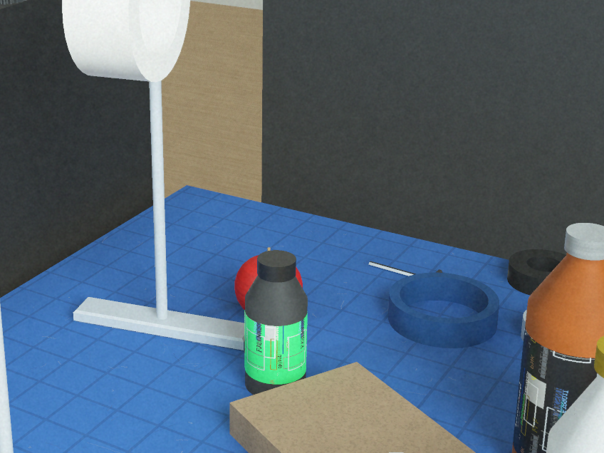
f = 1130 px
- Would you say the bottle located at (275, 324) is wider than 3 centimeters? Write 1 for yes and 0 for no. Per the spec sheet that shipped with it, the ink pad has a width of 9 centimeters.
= 1
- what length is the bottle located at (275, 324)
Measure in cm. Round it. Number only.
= 11
